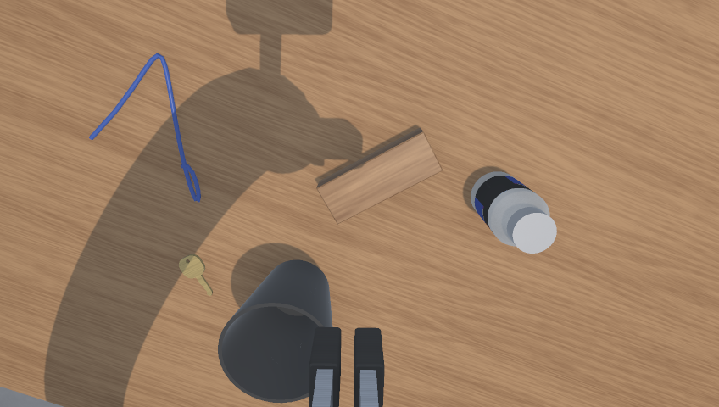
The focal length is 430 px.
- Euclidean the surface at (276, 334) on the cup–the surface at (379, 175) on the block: 17 cm.
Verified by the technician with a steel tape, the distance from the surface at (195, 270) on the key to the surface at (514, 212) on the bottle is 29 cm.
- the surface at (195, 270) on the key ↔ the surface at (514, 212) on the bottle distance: 29 cm.
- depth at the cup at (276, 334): 39 cm.
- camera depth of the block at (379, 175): 35 cm.
